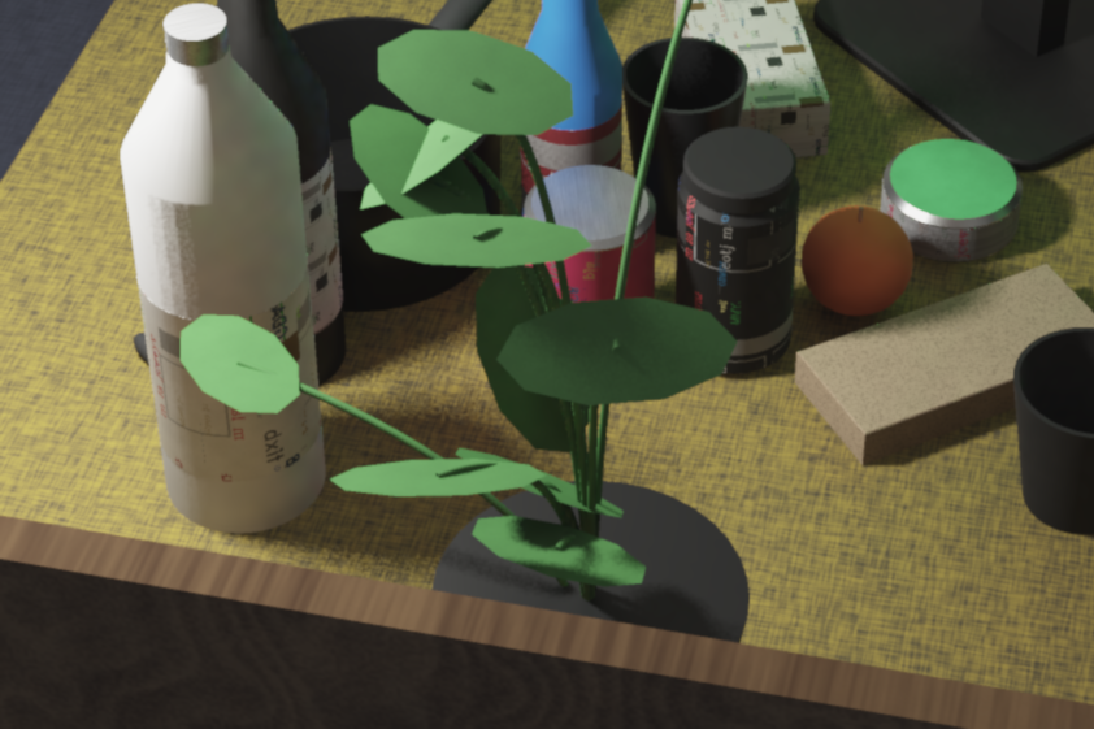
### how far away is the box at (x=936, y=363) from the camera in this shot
1.62 m

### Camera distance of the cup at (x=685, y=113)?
1.66 m

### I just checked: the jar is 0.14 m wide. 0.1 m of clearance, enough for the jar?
No

